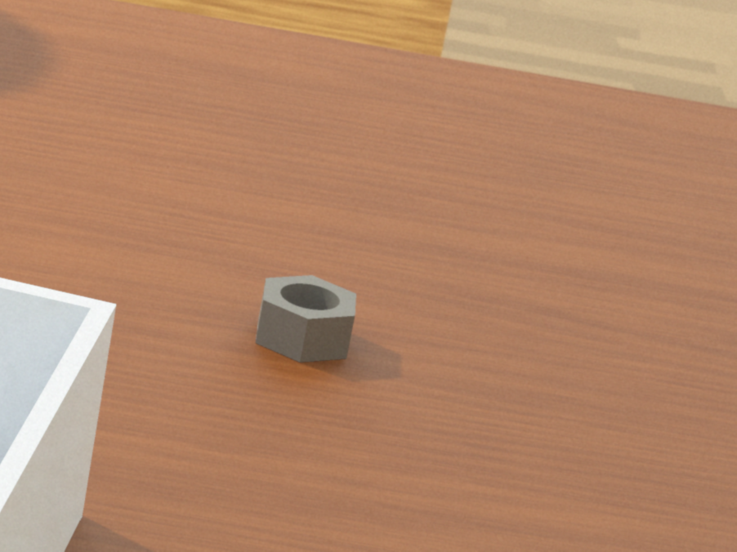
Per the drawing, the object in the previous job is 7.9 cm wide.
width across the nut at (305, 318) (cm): 2.6
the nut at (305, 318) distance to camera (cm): 78.3
